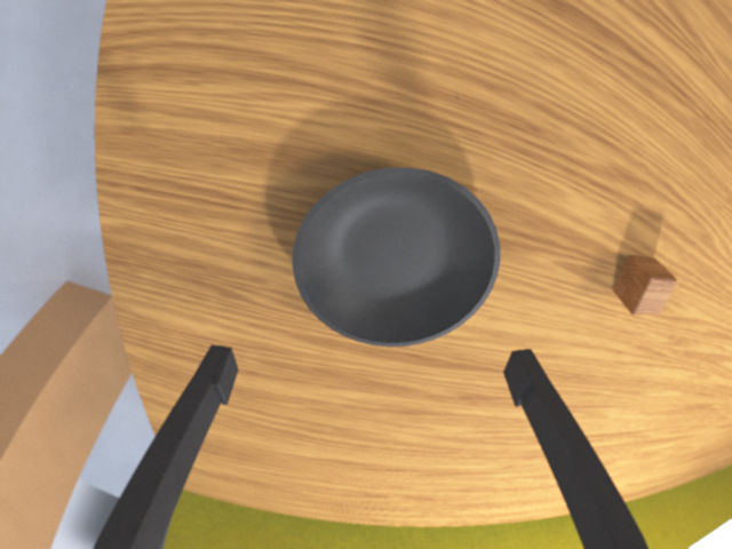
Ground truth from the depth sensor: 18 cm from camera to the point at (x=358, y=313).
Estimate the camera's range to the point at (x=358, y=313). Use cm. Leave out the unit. 18
